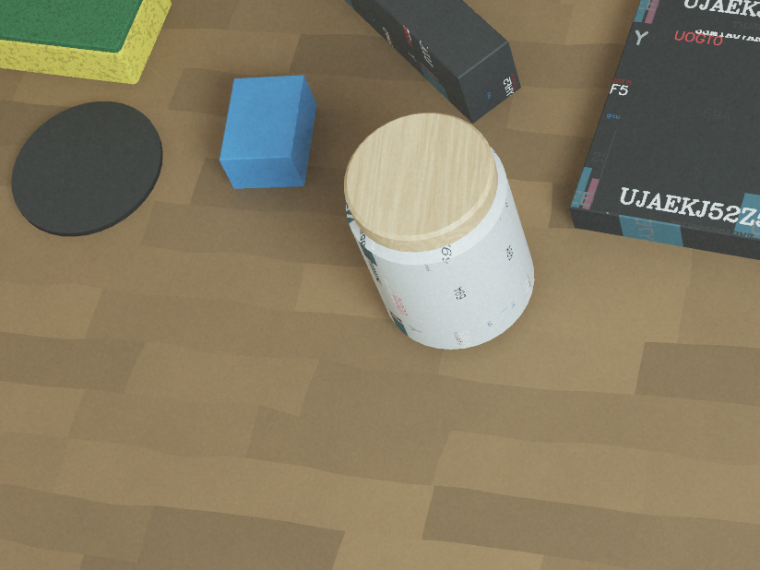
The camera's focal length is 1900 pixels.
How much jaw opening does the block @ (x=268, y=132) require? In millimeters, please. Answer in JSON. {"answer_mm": 51}
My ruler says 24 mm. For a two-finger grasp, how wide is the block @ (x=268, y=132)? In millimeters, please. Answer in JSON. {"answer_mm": 24}
